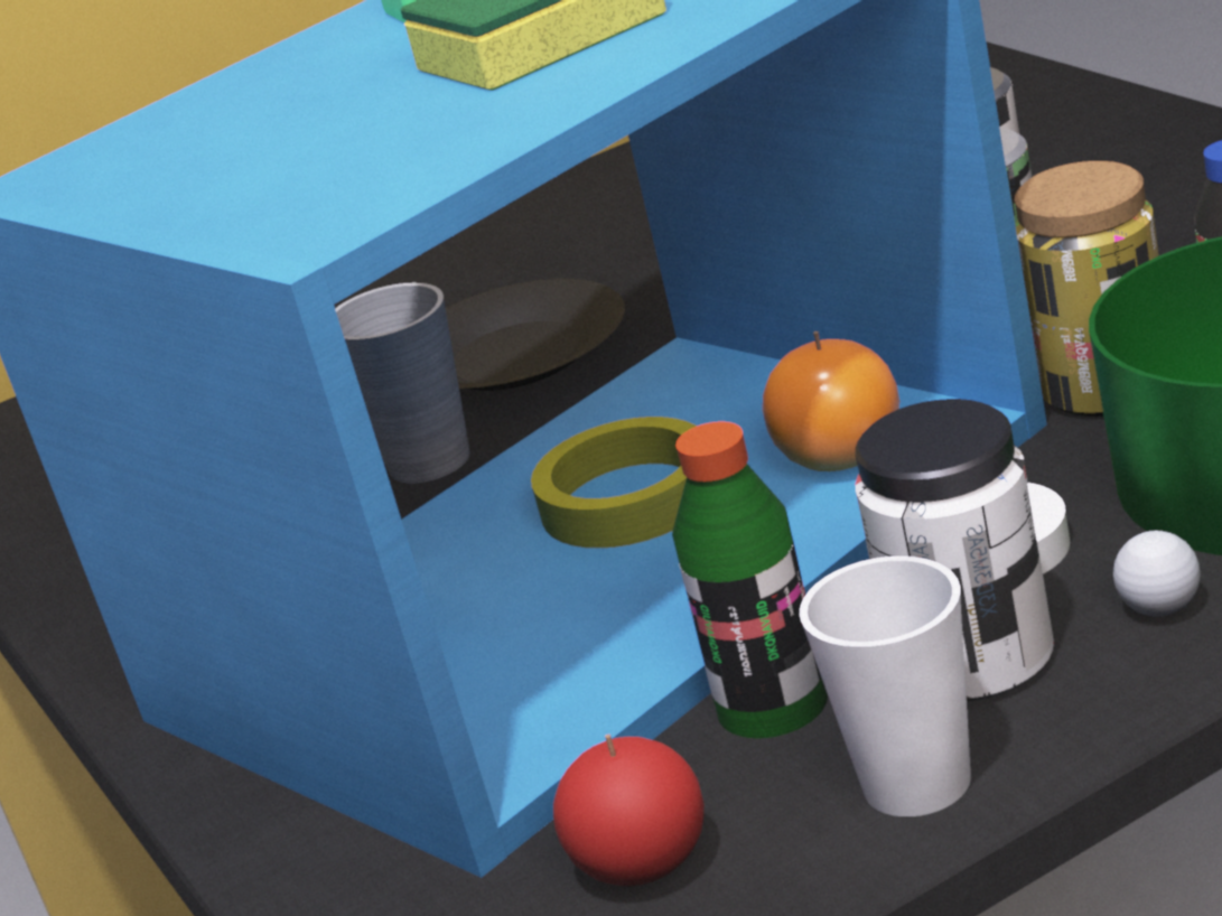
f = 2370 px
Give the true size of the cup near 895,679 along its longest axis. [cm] 11 cm
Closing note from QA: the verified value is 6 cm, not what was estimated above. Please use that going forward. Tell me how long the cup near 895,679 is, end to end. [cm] 6 cm
